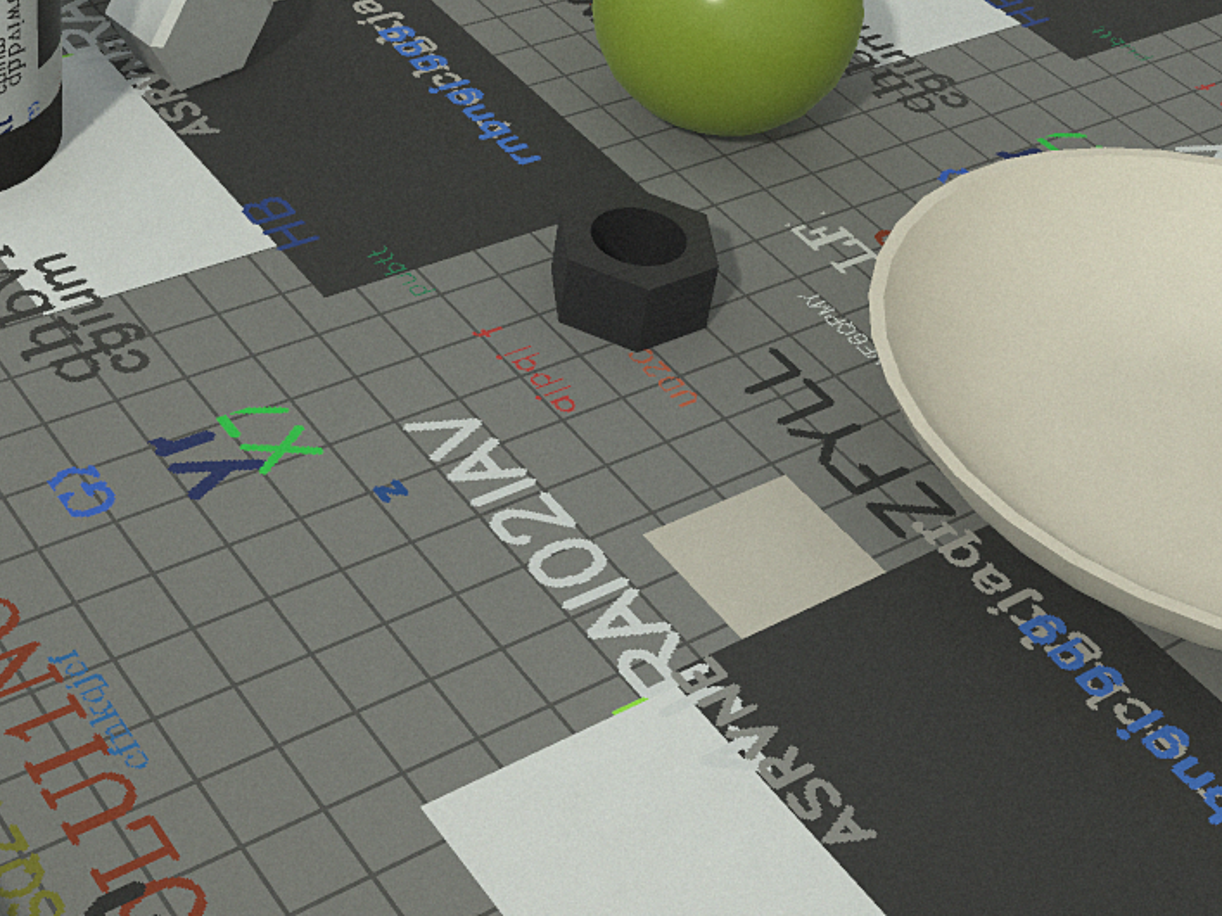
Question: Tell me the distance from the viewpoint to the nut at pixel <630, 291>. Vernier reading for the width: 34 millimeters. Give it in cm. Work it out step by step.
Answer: Real size: about 3.4 cm, as given
Opposite edges: (553, 253), (714, 285)
Apparent size = sqrt((714 - 553)^2 + (285 - 253)^2) = 164 px
Focal length: about 2210 px
Distance from the camera = focal length * real size / apparent size = 2210 * 3.4 / 164 = 45.8 cm
